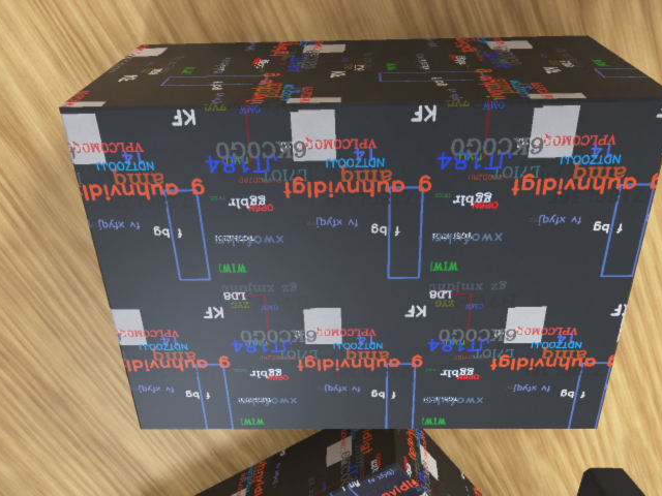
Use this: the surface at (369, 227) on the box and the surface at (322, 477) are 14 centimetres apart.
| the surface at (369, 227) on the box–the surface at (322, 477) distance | 14 centimetres |
